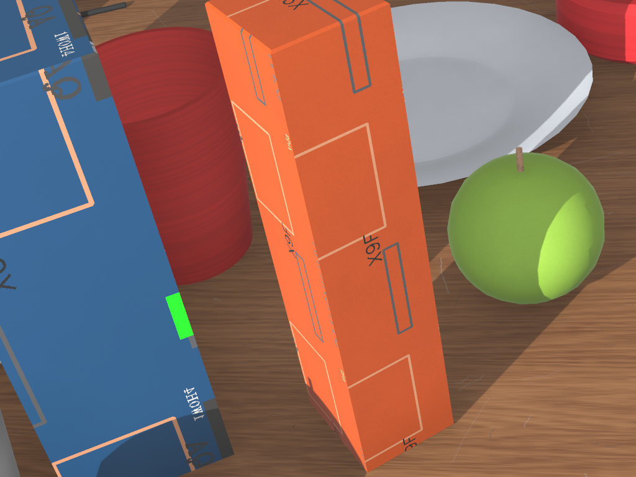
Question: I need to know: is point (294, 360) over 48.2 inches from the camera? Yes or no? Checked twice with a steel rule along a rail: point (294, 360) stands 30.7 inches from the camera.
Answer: no

